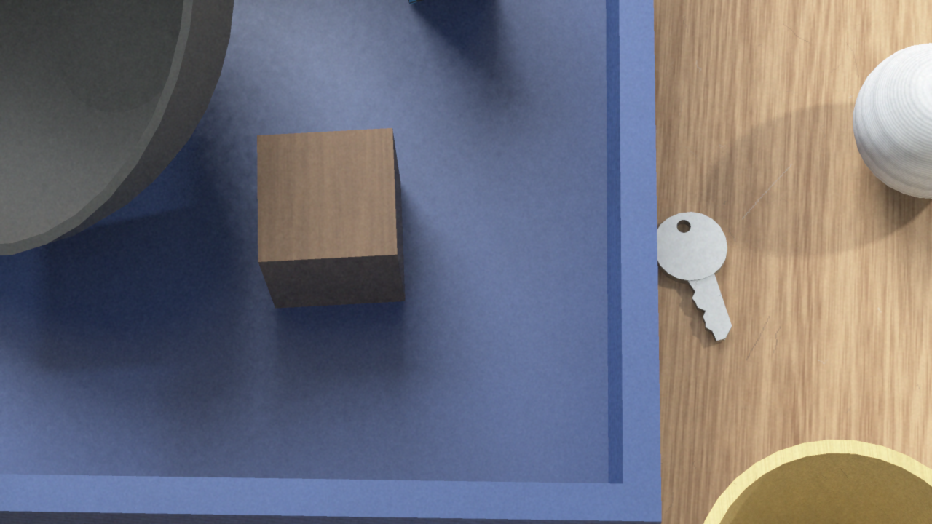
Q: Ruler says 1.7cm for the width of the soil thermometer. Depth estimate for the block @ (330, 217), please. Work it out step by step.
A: Physical size ≈ 3.8 cm
Opposite edges: (258, 222), (401, 214)
Apparent size = √((401 − 258)² + (222 − 214)²) = 143 px
Focal length ≈ 1840 px
Distance from the camera = focal length × physical size / apparent size = 1840 × 3.8 / 143 = 48.9 cm
